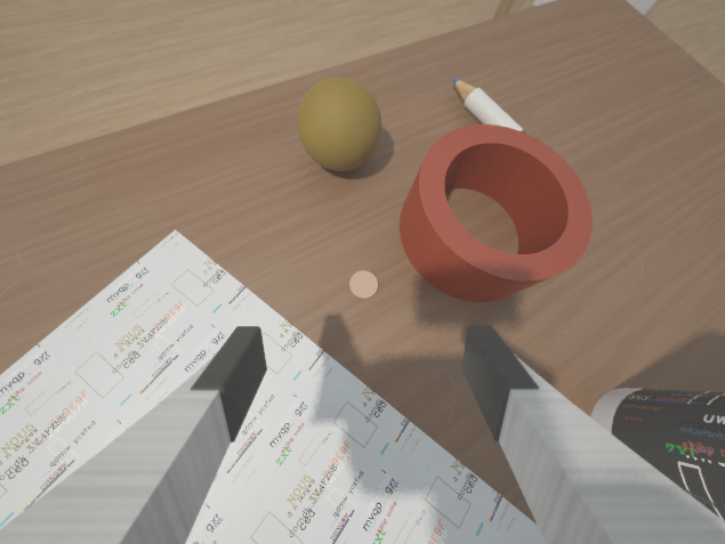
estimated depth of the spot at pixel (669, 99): 29.7 centimeters
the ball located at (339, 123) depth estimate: 17.3 centimeters
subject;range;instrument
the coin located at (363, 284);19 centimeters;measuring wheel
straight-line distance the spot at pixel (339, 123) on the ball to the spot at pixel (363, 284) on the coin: 9.8 centimeters
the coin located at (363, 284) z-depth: 19 centimeters
